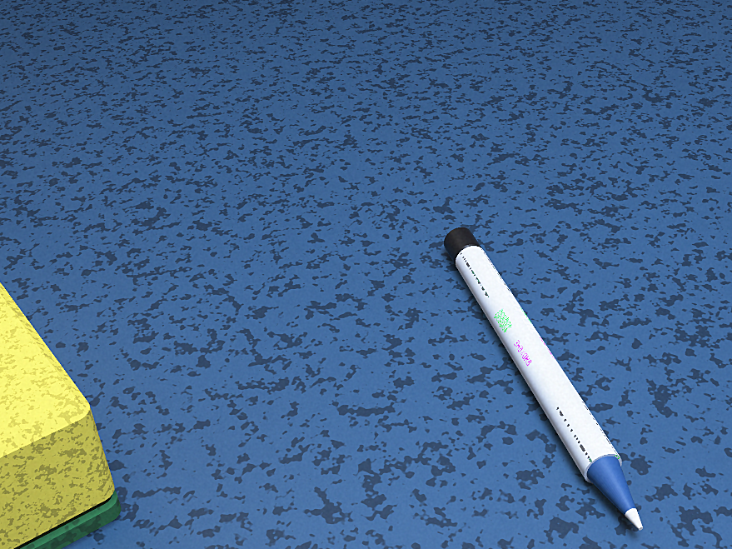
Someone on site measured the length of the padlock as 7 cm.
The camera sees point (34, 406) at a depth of 19 cm.
